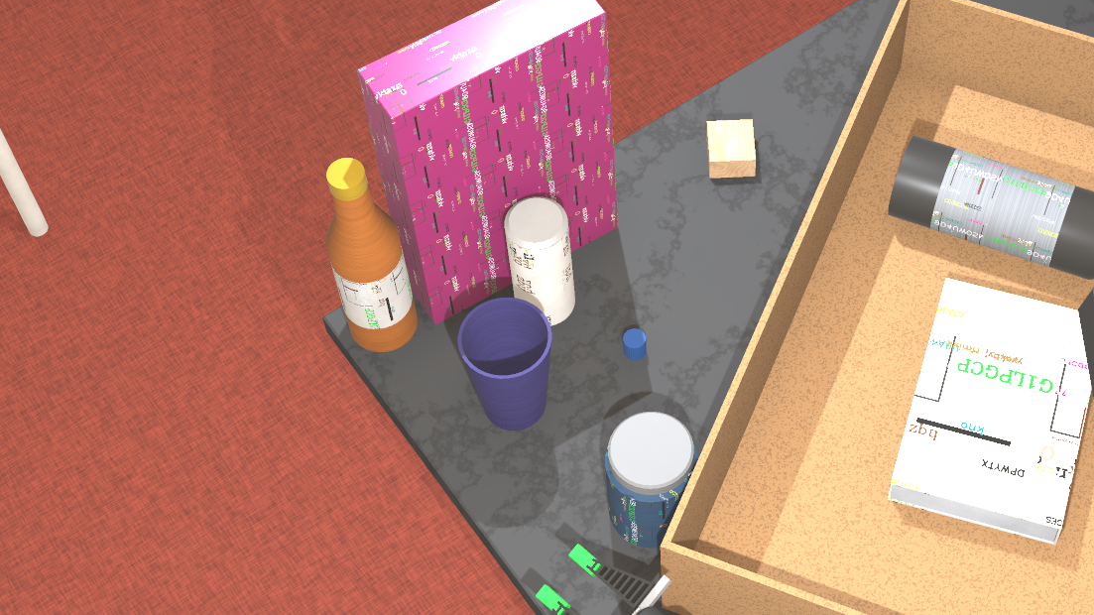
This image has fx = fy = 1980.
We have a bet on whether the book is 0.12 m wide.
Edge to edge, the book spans 0.14 m.
